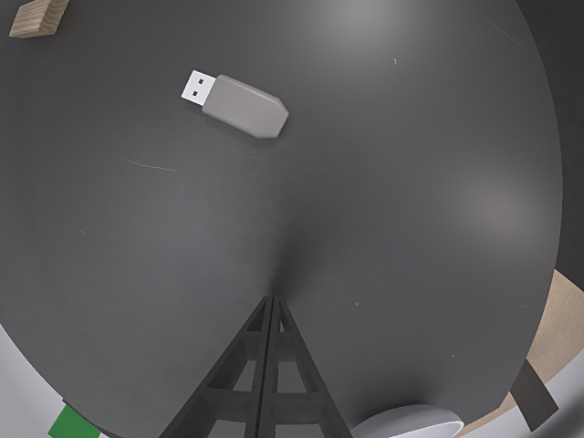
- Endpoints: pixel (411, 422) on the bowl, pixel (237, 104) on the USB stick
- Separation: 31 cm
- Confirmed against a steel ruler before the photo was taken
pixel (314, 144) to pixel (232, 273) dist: 9.6 cm
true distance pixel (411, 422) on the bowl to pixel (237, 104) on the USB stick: 31 cm
